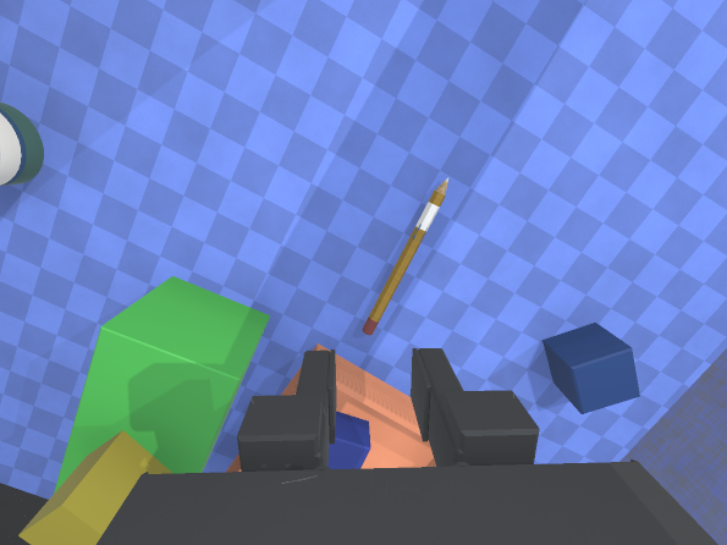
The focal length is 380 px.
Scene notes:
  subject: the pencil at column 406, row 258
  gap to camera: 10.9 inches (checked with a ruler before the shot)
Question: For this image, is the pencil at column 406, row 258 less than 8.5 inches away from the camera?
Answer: no

